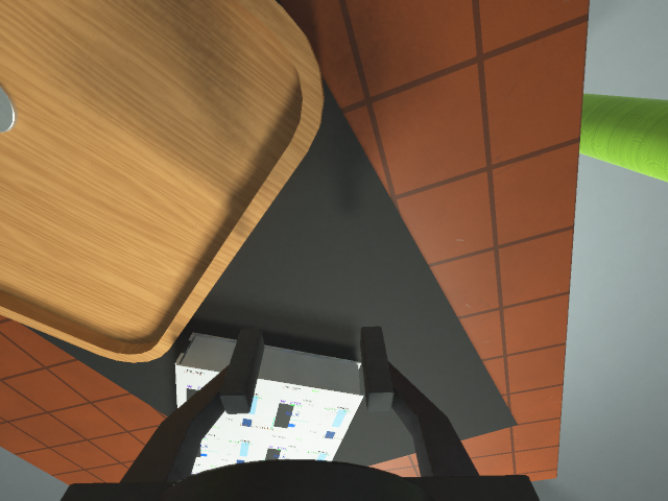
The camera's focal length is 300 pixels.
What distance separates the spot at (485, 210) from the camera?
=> 0.151m
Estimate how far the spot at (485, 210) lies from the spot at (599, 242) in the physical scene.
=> 1.316m
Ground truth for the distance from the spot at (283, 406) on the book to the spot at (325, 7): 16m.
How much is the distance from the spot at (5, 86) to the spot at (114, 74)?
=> 0.047m
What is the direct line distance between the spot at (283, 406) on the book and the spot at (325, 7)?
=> Roughly 0.215m. The 16m figure must have the wrong number or unit.
